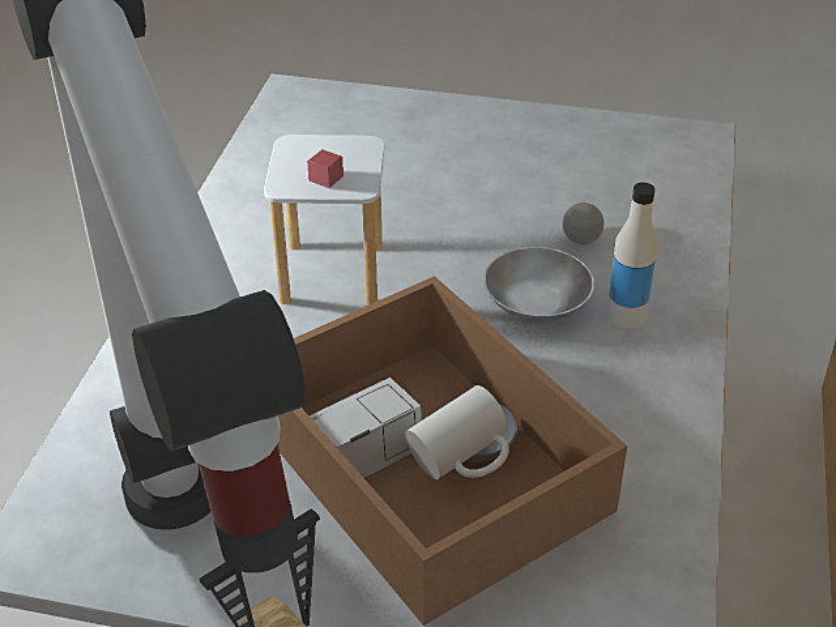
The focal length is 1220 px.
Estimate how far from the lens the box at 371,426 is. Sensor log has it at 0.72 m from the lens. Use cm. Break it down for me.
Depth ~ 72.0 cm (as stated)
There's nothing to calculate: the depth is 72.0 cm.
